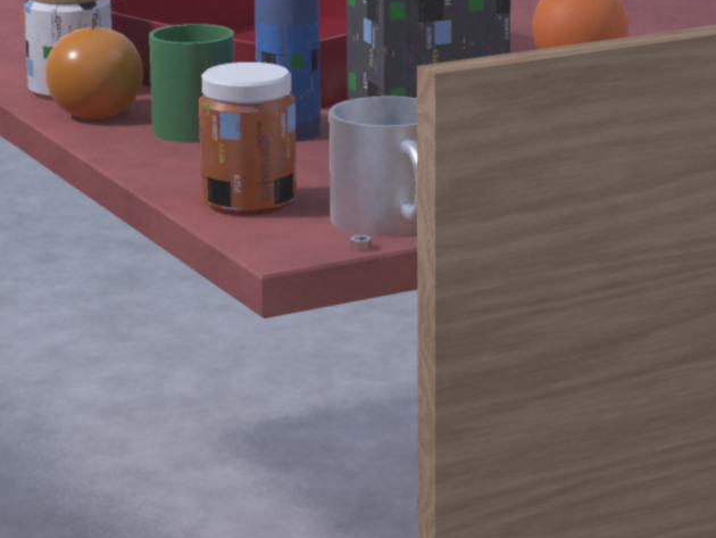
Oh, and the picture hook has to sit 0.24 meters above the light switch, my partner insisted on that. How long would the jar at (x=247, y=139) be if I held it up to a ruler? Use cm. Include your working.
Distance ~ 167.3 cm
Edge pixels: (246, 62), (249, 214)
Span in pixels = sqrt((249 - 246)**2 + (214 - 62)**2) = 152 px
Focal length ~ 2380 px
Physical span = distance * span in pixels / focal length = 167.3 * 152 / 2380 = 10.7 cm
